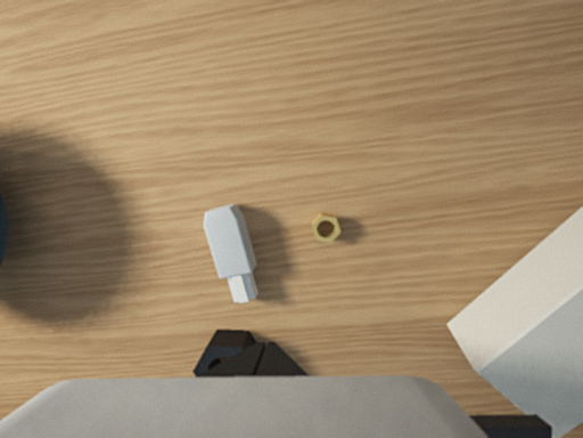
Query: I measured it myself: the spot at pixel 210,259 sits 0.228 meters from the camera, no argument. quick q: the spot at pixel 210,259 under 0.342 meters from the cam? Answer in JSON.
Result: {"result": true}
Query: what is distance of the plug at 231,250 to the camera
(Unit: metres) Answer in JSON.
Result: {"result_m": 0.209}
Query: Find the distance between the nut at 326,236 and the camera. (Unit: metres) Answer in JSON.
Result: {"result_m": 0.21}
